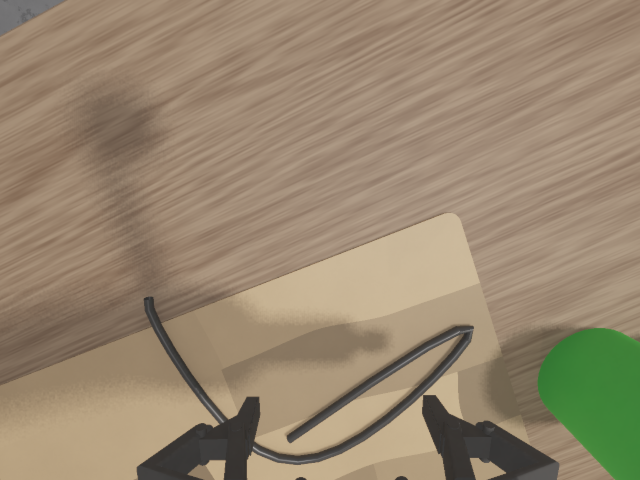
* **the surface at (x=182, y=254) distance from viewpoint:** 215 mm
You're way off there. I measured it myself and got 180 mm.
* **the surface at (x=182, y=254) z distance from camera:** 180 mm
